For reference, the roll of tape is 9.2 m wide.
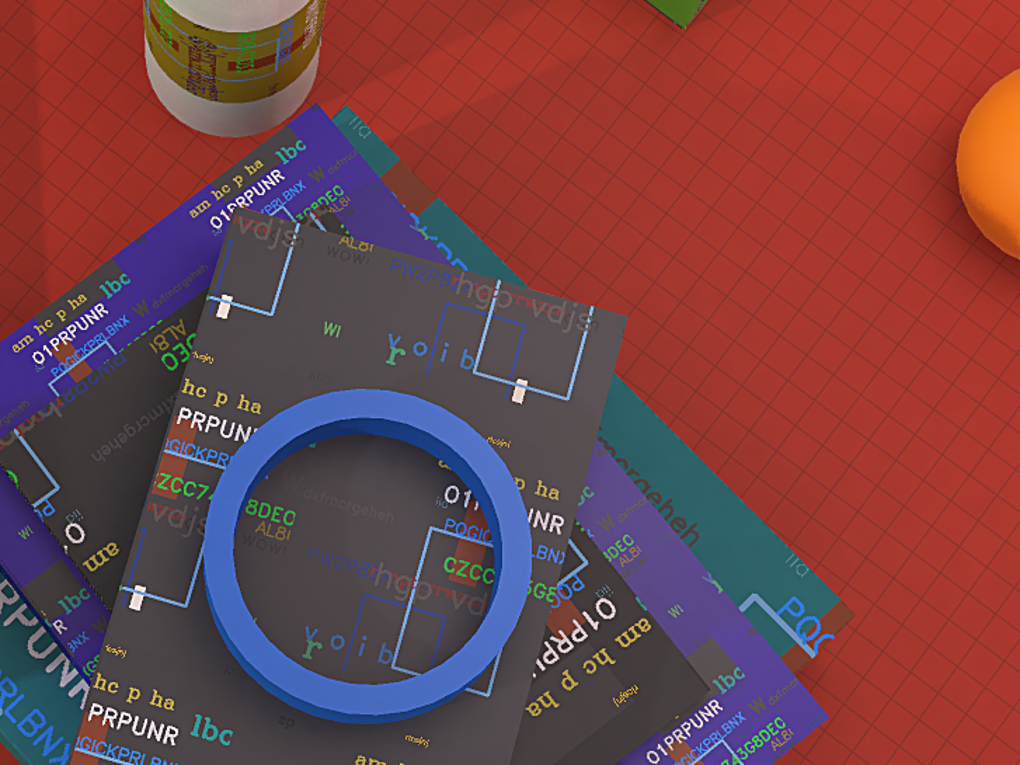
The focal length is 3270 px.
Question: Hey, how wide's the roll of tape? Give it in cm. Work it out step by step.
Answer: 9.2 m can't be right, so I'll go by the picture.
Distance: about 92.2 cm
Opposite edges: (204, 556), (531, 556)
Span in the image = 531 - 204 = 327 px
Physical span = distance * span in the image / focal length = 92.2 * 327 / 3270 = 9.2 cm
